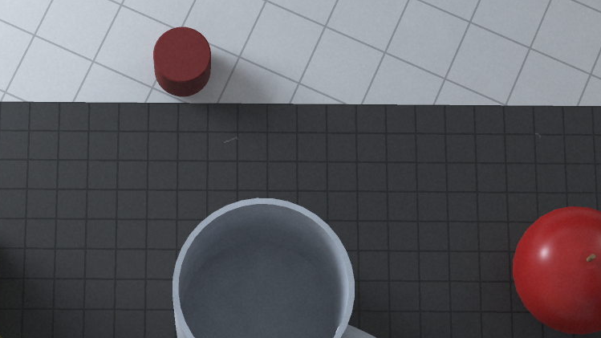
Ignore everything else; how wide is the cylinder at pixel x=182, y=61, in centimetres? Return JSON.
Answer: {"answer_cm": 3.2}
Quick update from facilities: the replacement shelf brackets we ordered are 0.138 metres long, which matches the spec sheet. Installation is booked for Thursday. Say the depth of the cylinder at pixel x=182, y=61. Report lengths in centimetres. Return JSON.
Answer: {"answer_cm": 100.9}
